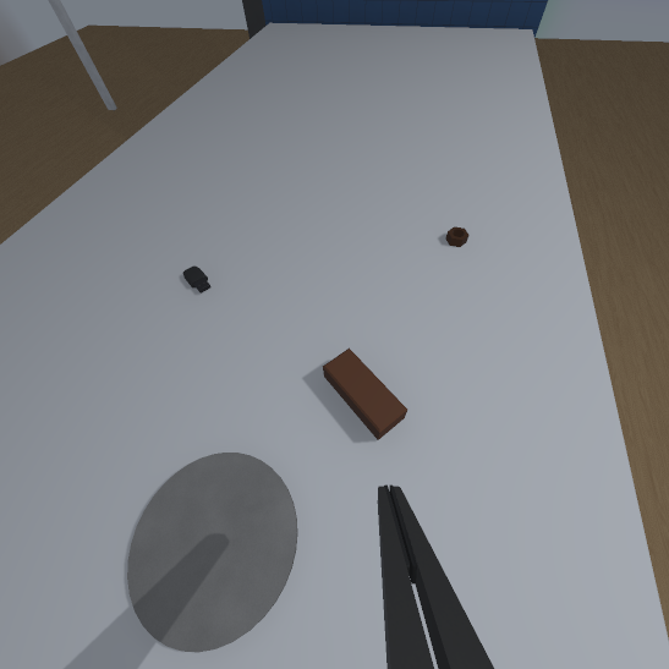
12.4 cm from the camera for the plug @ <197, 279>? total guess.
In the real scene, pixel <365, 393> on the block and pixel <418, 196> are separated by 28.1 cm, point to point.
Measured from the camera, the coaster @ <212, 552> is 20 cm away.
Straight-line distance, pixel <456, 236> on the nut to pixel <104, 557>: 40 cm.
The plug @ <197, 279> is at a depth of 32.5 cm.
